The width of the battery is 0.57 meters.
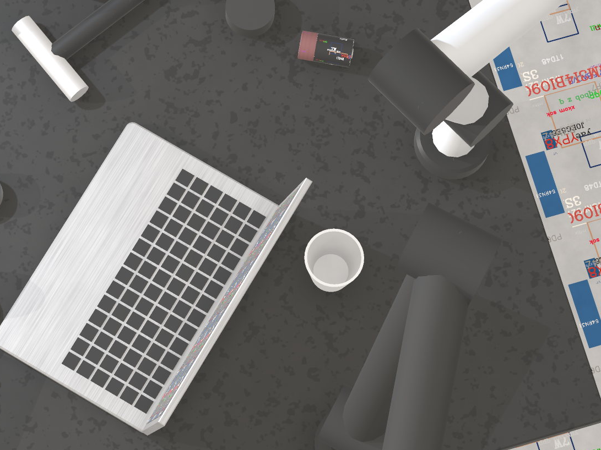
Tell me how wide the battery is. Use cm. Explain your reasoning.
0.57 meters can't be right, so I'll go by the picture.
Depth ≈ 243.7 cm
Edges: (323, 63), (328, 35)
Span in pixels = √((328 − 323)² + (63 − 35)²) = 28 px
Focal length ≈ 2110 px
Physical span = depth × span in pixels ÷ focal length = 243.7 × 28 ÷ 2110 = 3.2 cm
